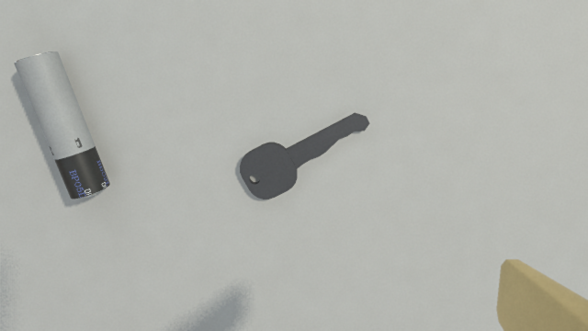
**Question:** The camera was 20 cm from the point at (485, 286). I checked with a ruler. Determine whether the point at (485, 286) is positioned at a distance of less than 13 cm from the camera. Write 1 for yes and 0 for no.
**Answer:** 0

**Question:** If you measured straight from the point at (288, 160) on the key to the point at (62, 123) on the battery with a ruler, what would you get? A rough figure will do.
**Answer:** I get 8 cm.

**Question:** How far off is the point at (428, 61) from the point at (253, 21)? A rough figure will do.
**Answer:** It comes to 6 cm.

